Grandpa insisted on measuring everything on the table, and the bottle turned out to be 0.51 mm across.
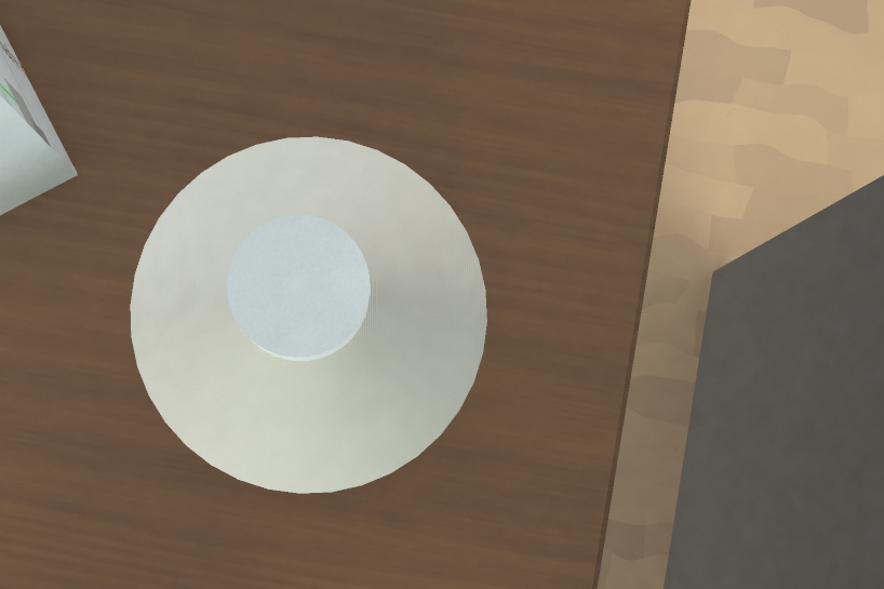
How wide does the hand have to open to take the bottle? I think there's been a mix-up: it looks like 87 mm, not 0.51 mm.
